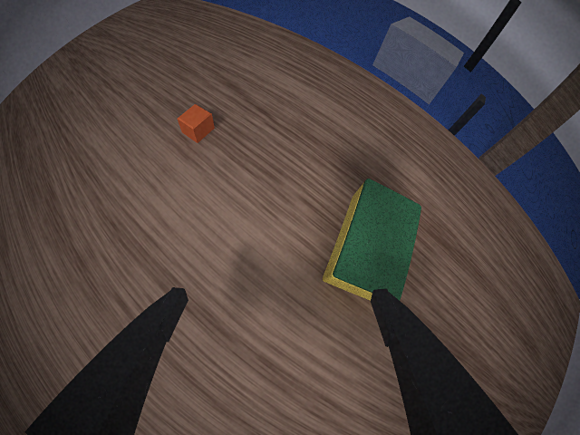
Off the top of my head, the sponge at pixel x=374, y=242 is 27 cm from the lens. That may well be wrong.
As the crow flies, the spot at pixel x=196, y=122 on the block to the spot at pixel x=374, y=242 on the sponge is 20 cm.
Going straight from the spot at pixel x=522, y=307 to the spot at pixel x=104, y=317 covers 49 cm.
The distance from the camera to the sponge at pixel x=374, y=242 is 19 cm.
